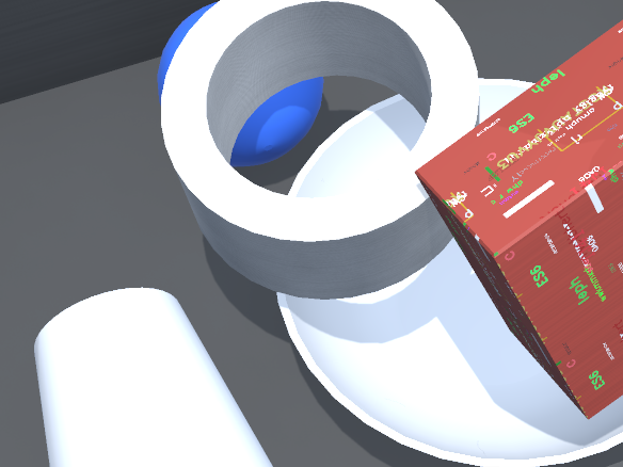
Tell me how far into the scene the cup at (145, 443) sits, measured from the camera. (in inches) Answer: 17 in
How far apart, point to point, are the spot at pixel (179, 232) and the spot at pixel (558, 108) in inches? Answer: 8 in
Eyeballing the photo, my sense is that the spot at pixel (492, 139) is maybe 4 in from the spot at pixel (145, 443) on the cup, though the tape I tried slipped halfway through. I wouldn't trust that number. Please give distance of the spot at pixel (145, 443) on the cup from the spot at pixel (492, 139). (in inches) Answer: 6 in
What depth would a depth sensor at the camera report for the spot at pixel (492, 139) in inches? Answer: 17 in
